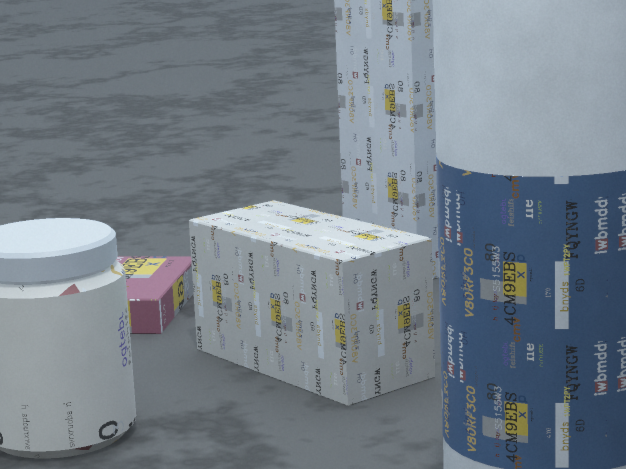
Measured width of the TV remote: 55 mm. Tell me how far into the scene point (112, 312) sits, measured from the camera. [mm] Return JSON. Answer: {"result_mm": 760}
